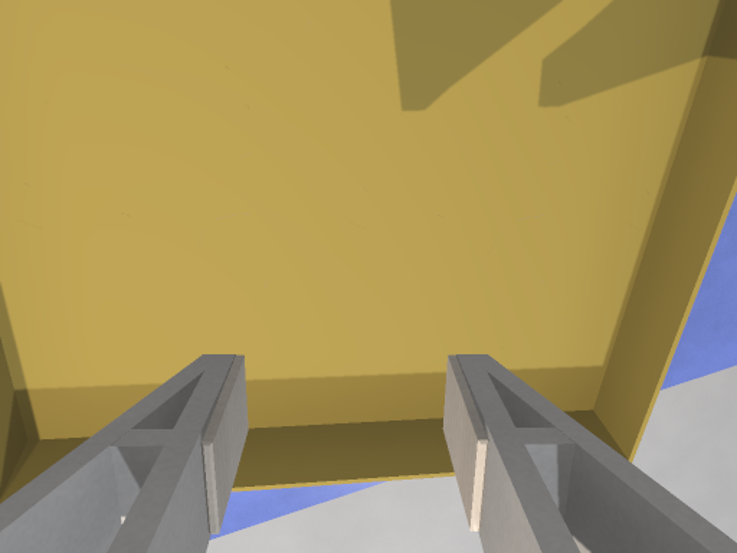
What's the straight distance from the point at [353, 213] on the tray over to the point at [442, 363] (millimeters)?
92 millimetres.

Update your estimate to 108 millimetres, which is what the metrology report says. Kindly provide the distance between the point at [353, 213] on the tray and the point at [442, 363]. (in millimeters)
108 millimetres.

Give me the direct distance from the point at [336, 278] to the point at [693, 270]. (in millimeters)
174 millimetres.

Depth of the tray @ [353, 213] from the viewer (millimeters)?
288 millimetres.

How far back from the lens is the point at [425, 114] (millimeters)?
270 millimetres.

